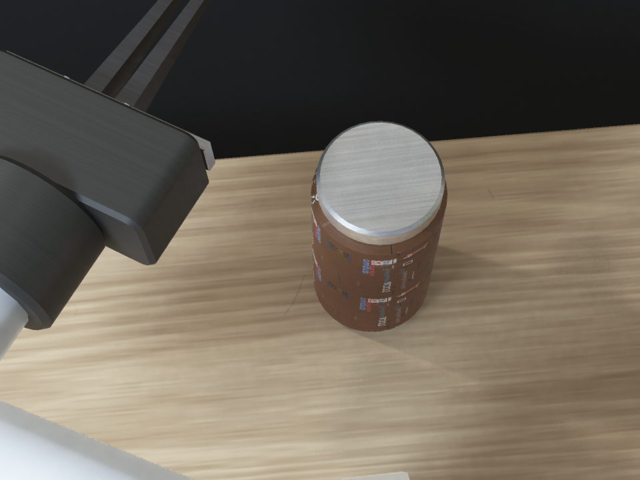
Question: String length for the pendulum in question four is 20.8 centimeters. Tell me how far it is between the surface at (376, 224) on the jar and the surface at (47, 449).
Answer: 29.3 centimeters

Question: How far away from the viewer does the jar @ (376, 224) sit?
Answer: 63.1 centimeters

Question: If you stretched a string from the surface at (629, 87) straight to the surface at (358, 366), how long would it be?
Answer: 47.1 centimeters

